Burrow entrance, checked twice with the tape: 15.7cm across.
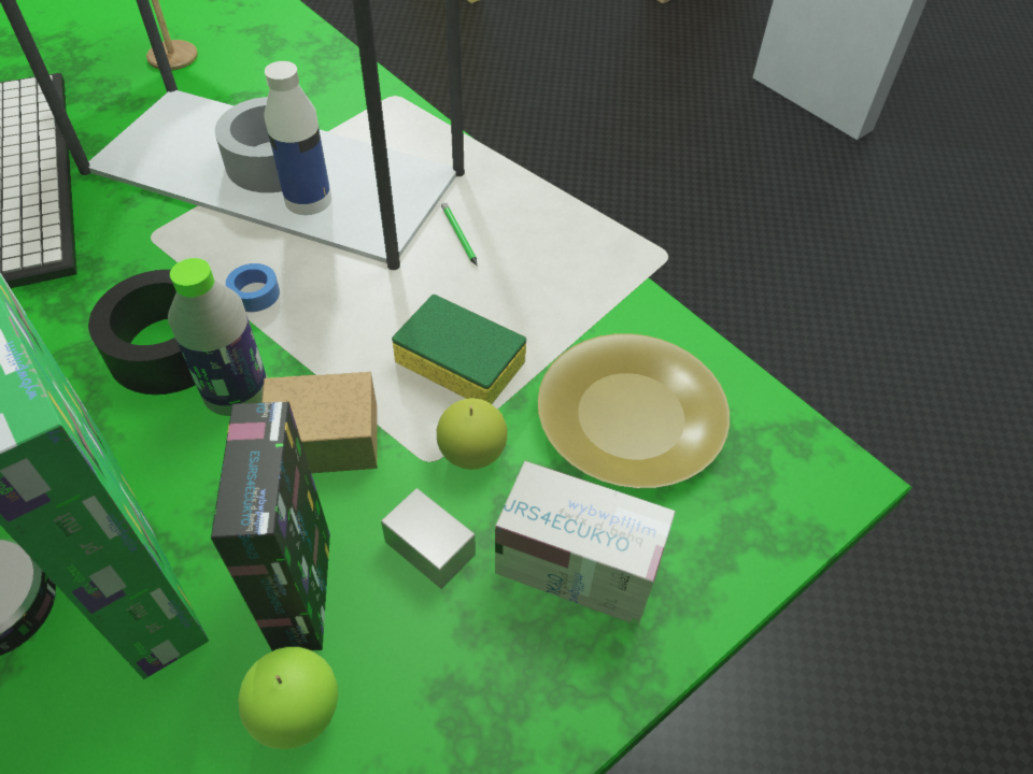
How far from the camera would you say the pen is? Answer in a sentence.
The camera is separated from the pen by 90.1cm.
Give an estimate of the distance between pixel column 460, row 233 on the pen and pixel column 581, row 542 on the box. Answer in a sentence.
The distance from pixel column 460, row 233 on the pen to pixel column 581, row 542 on the box is 41.5cm.
